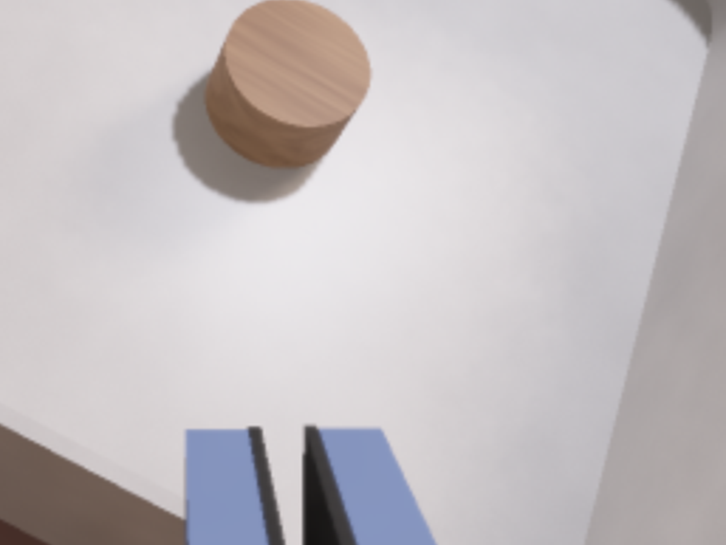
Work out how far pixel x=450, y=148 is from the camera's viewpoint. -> 38.5 centimeters.
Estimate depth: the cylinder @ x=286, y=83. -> 34.2 centimeters.
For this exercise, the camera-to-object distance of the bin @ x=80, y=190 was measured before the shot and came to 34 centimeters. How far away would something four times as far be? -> 136 centimeters.
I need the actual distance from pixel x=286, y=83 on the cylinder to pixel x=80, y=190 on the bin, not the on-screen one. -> 6.9 centimeters.
